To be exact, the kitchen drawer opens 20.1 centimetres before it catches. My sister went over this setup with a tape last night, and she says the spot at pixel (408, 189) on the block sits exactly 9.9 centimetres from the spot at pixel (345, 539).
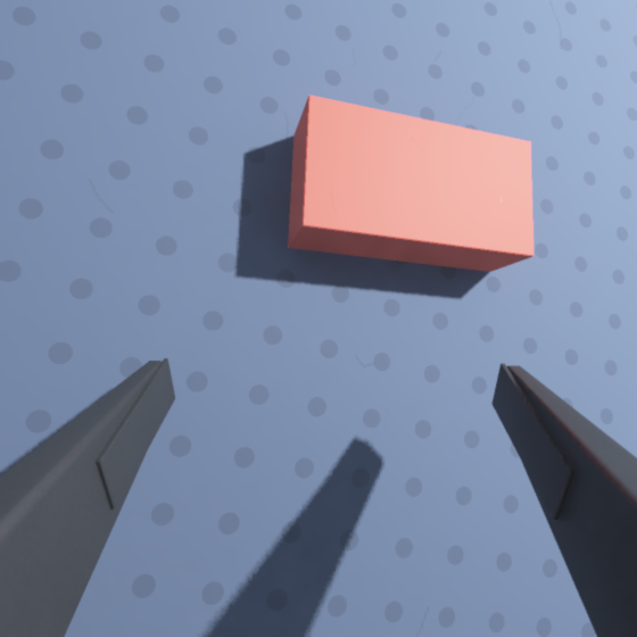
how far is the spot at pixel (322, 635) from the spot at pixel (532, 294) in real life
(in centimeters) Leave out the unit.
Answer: 12.3
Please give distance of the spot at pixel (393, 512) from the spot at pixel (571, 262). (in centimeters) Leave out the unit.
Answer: 10.7
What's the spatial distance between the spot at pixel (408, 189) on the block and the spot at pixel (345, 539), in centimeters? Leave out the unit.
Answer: 9.9
